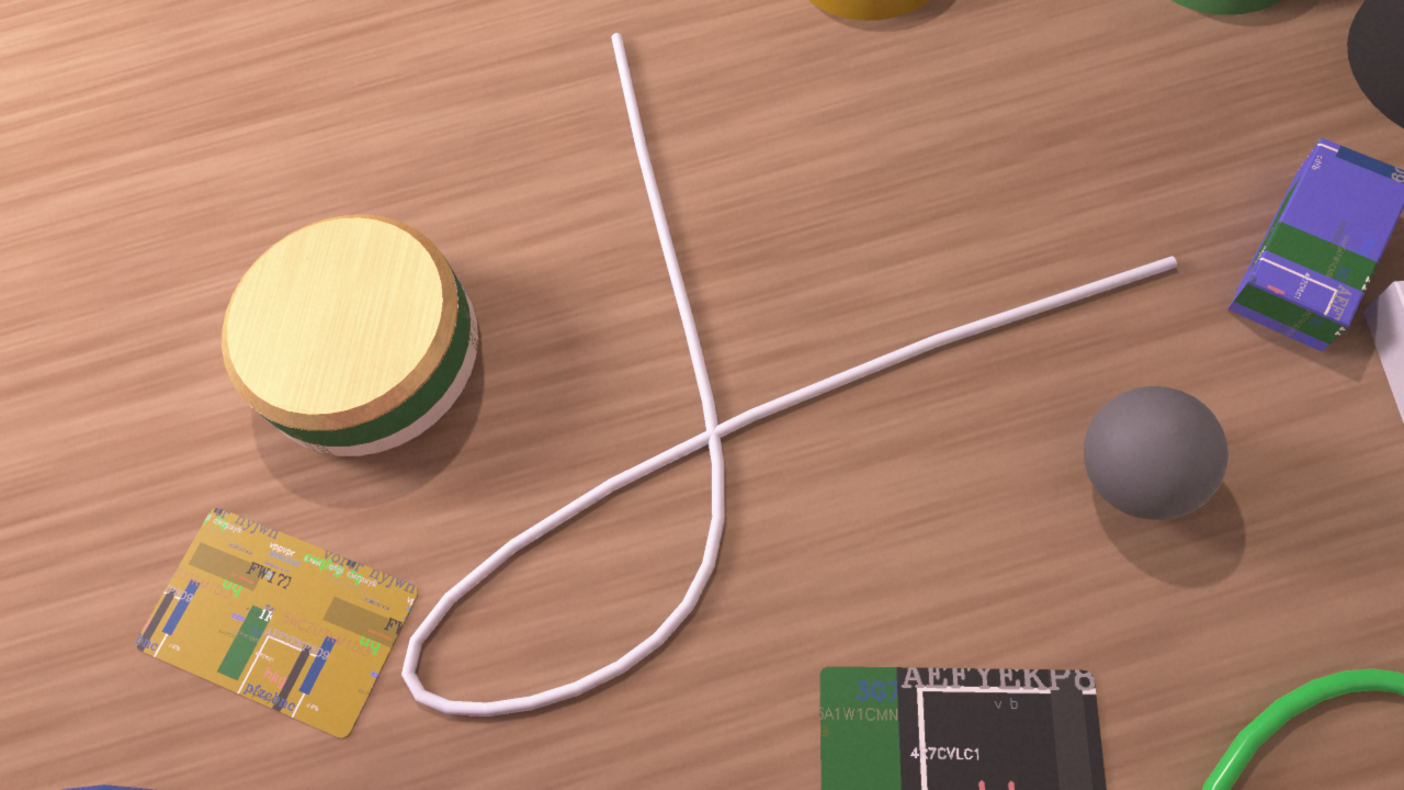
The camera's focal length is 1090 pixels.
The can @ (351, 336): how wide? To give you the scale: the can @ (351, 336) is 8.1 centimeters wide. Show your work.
True size ≈ 8.1 cm (as stated)
There's nothing to calculate: the width is 8.1 cm.
